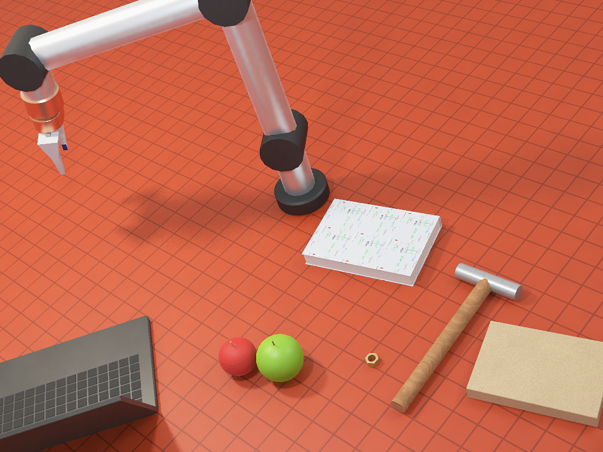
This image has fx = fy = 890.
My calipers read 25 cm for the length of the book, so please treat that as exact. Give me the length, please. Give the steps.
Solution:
Actual size ≈ 25.0 cm (given)
Answer: 25.0 cm
